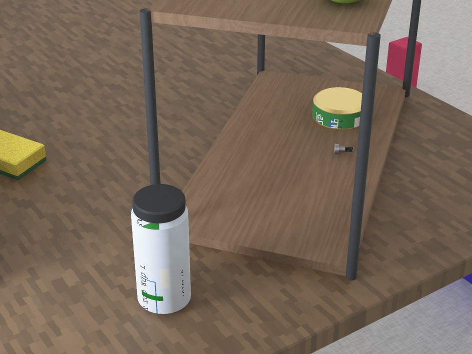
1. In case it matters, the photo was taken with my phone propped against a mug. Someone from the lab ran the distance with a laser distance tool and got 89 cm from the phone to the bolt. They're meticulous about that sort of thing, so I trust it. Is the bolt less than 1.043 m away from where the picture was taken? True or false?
True
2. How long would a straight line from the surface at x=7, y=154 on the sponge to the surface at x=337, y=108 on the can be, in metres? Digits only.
0.377
